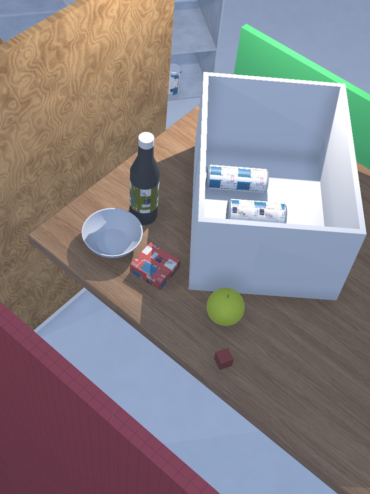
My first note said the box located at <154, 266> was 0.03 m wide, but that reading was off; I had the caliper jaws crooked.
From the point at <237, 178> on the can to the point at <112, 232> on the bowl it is 0.3 m.
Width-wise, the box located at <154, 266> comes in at 0.08 m.
